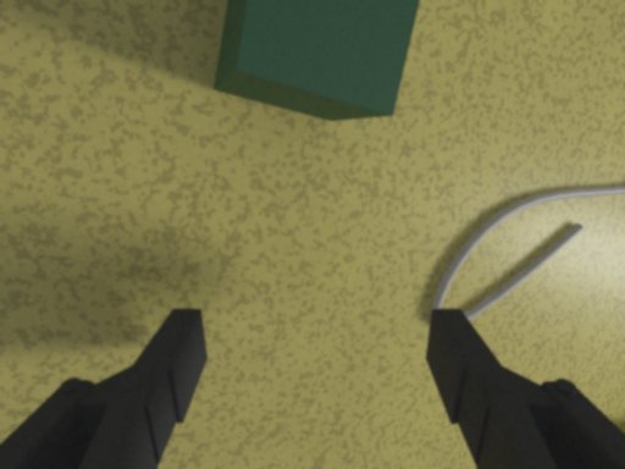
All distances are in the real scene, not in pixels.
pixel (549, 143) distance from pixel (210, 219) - 166 millimeters
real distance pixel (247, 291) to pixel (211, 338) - 23 millimeters
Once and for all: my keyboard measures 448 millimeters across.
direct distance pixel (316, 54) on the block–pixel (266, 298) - 95 millimeters
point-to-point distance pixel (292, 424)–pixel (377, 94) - 145 millimeters
